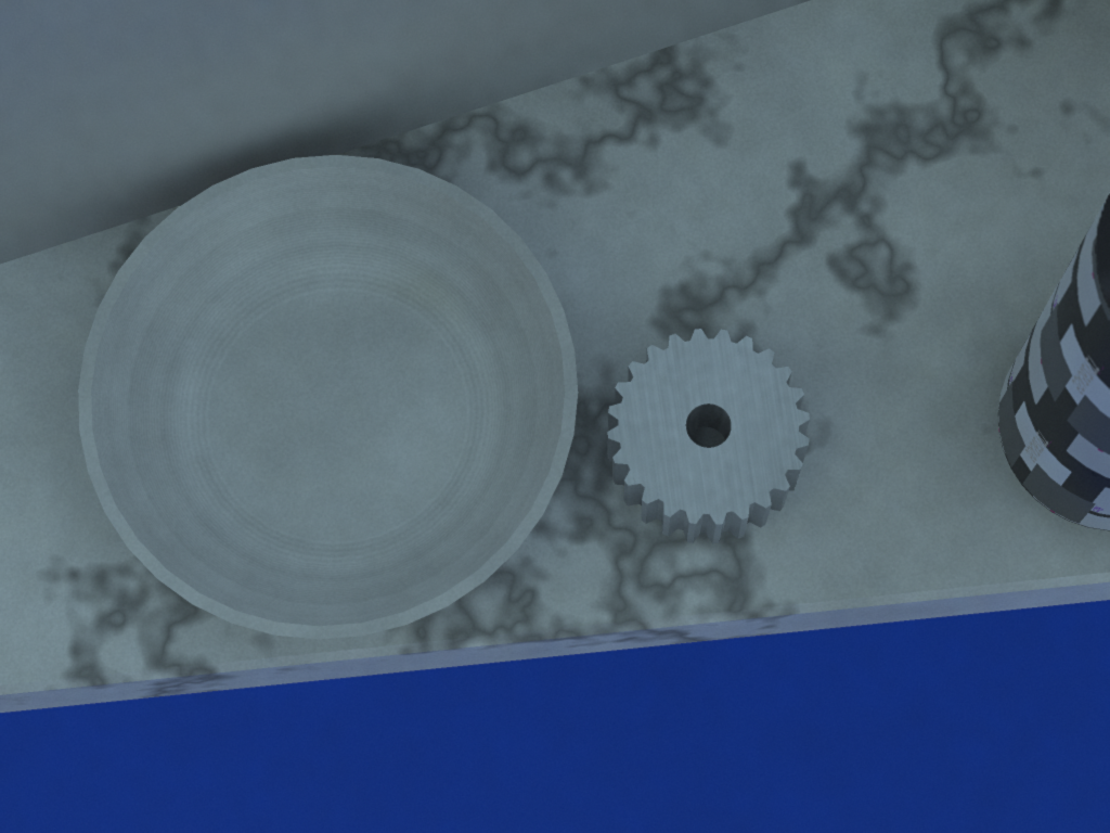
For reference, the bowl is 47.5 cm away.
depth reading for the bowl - 47.5 cm.
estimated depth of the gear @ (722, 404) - 45.8 cm.
